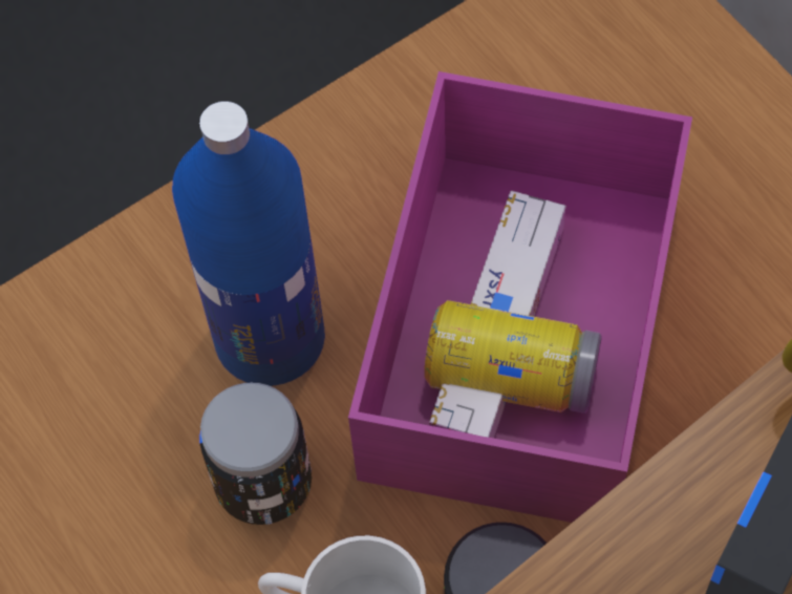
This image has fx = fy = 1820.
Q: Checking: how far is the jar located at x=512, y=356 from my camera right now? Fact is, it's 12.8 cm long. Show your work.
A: Real span = 12.8 cm (given)
Edges: (428, 341), (595, 373)
Span in the image = sqrt((595 - 428)^2 + (373 - 341)^2) = 170 px
Depth = focal length * real span / span in the image = 1820 * 12.8 / 170 = 137.0 cm
